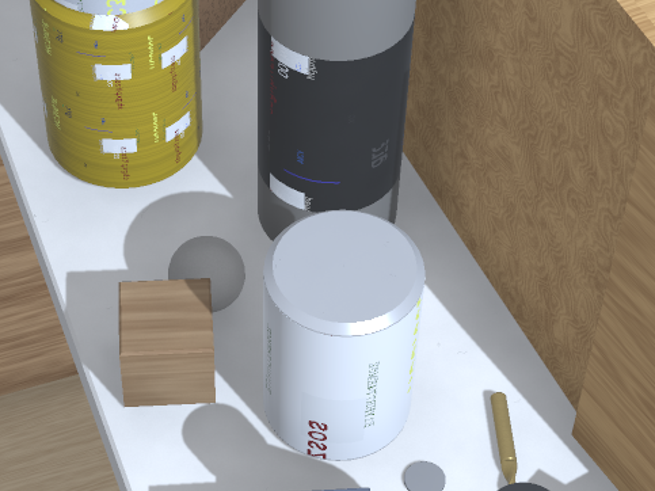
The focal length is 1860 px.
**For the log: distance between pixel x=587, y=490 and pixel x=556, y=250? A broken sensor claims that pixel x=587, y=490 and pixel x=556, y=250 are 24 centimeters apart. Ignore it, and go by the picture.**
11.9 centimeters

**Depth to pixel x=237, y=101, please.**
106.3 centimeters

